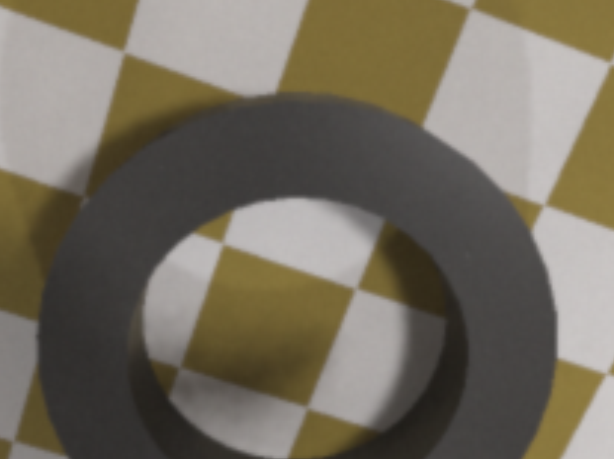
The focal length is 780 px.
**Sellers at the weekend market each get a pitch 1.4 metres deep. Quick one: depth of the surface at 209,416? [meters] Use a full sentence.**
The distance between the lens and the surface at 209,416 is 0.2 metres.

